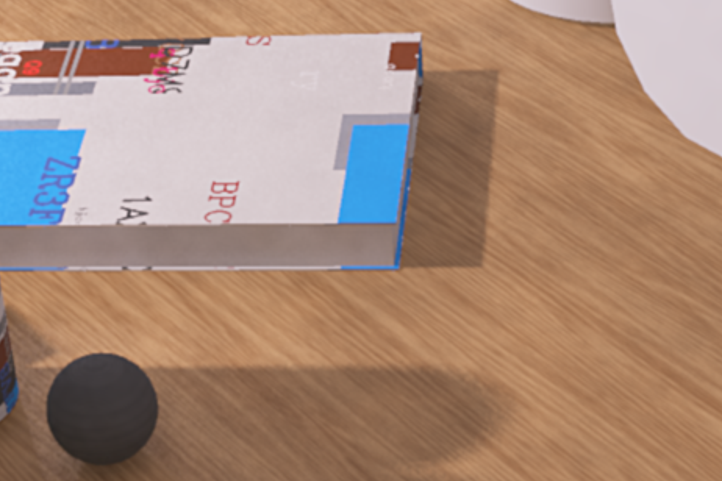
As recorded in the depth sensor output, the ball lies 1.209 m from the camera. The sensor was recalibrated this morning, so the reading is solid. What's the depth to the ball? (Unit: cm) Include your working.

Distance from the camera = 120.9 cm (as stated)
So the depth is 120.9 cm.
